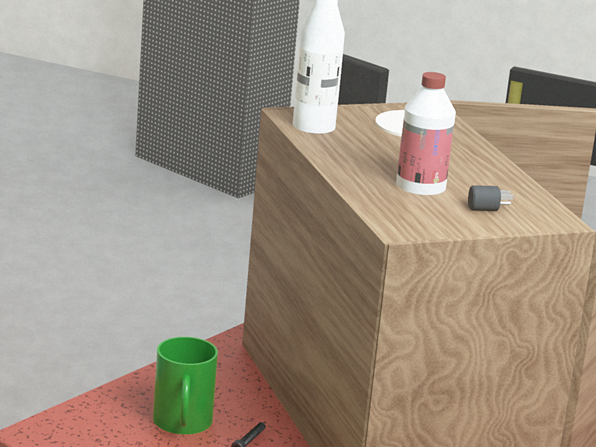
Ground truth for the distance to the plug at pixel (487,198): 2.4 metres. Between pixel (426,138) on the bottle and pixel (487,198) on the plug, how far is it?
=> 0.12 metres
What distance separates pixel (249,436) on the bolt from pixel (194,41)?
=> 3.35 metres
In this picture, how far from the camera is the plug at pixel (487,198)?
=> 2.4 metres
